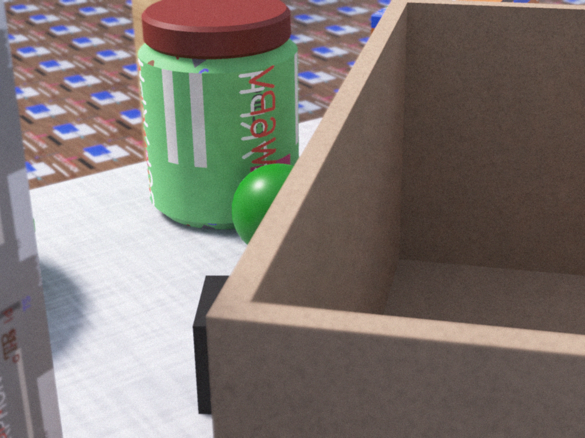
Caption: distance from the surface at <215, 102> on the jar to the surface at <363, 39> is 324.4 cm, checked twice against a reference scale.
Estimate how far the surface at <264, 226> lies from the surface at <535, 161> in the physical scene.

Going straight from the surface at <535, 161> to the surface at <264, 226> covers 23.1 cm.

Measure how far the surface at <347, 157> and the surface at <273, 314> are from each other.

The vector from the surface at <347, 157> to the surface at <273, 314> has a length of 11.3 cm.

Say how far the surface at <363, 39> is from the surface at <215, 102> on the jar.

The surface at <215, 102> on the jar and the surface at <363, 39> are 324.4 cm apart.

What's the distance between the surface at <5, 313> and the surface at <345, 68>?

The vector from the surface at <5, 313> to the surface at <345, 68> has a length of 315.7 cm.

